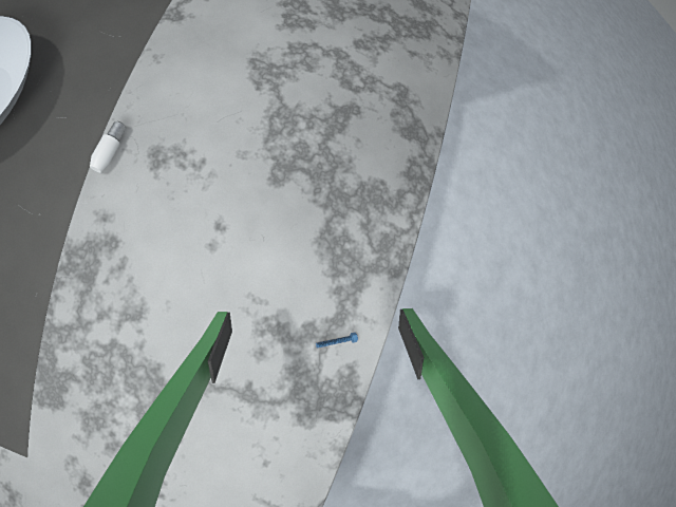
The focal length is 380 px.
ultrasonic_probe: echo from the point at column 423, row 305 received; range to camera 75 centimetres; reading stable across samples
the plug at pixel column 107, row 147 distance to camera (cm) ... 16.1
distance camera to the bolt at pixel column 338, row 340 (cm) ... 18.6
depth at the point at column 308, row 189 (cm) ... 19.9
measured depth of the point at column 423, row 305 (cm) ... 75
